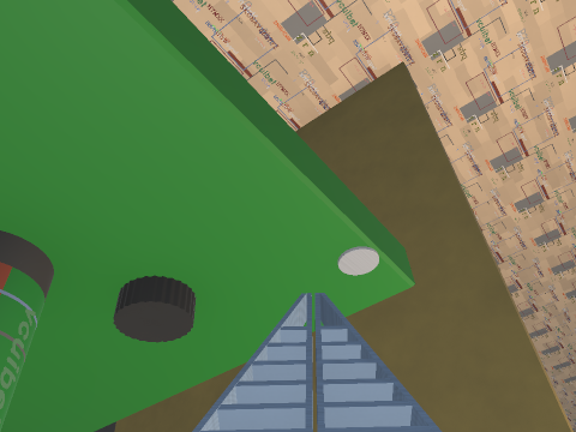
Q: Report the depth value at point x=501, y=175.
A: ~113.2 cm
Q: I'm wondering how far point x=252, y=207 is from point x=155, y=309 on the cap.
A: ~7.1 cm
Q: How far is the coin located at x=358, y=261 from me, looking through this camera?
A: ~23.3 cm
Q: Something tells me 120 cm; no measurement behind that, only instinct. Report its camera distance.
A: ~23.3 cm
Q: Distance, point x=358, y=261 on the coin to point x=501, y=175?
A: ~102.9 cm
